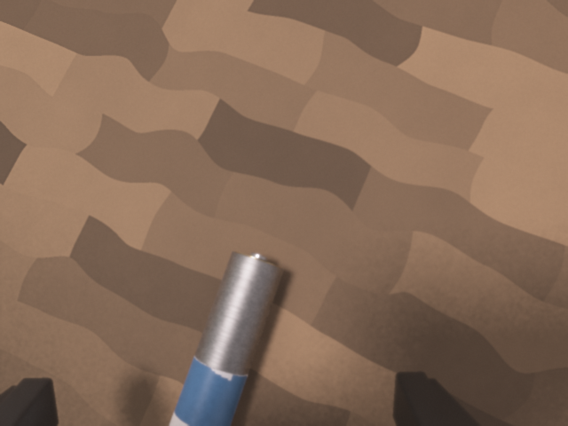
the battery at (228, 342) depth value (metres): 0.11
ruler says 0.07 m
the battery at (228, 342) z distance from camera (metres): 0.07
